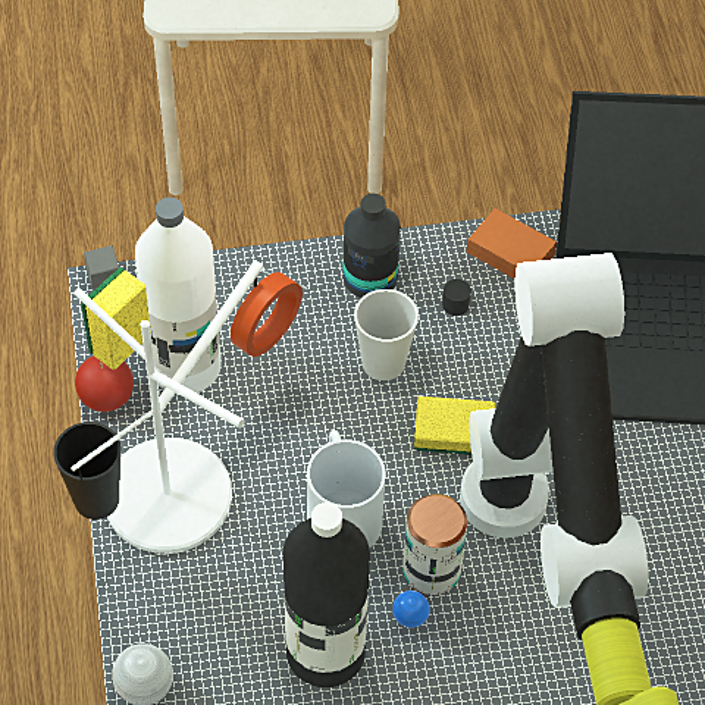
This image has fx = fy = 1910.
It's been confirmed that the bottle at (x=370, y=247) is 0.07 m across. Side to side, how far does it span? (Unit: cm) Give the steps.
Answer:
Physical span = 7.0 cm (as stated)
So the width is 7.0 cm.
